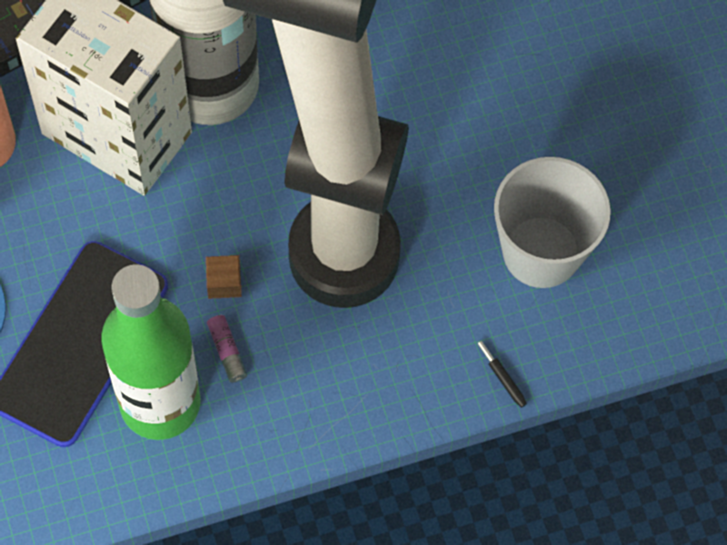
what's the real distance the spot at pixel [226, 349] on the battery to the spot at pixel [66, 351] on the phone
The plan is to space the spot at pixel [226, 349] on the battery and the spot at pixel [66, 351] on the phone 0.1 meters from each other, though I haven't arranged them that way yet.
~0.12 meters

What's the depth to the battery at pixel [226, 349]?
It's roughly 1.61 meters from the lens.

